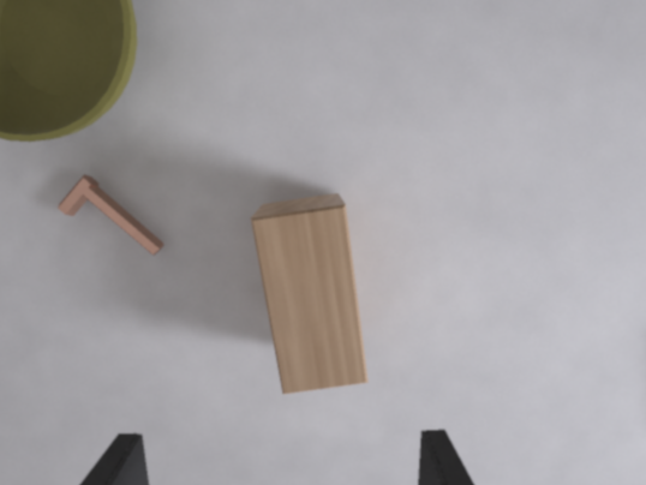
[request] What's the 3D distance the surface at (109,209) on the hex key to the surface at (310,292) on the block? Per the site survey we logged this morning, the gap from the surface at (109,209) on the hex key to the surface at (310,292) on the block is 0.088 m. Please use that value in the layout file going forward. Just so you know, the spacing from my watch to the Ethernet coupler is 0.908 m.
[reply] 0.088 m
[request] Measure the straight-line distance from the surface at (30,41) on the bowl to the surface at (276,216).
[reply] ~0.115 m
